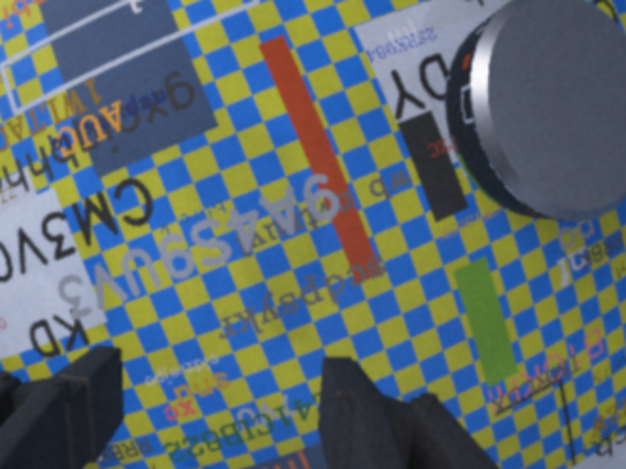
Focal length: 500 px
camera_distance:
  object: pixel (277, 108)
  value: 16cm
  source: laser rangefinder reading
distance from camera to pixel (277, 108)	16cm
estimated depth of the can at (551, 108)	13.7cm
